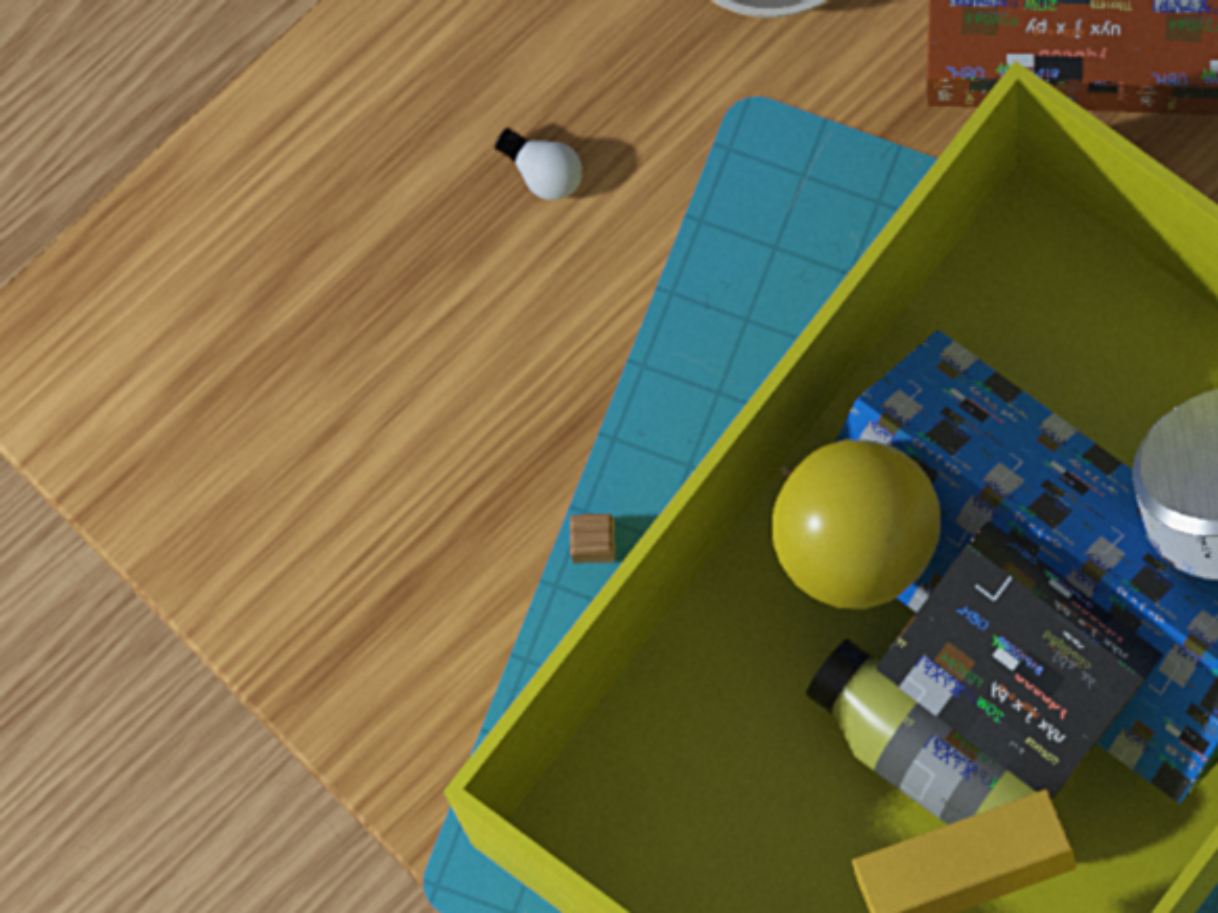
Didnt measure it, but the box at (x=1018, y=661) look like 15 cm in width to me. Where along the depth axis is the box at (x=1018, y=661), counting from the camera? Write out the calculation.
Real size: about 8.8 cm
Endpoints: (931, 594), (1105, 727)
Apparent size = sqrt((1105 - 931)^2 + (727 - 594)^2) = 219 px
Focal length: about 5280 px
Depth = focal length * real size / apparent size = 5280 * 8.8 / 219 = 212.2 cm
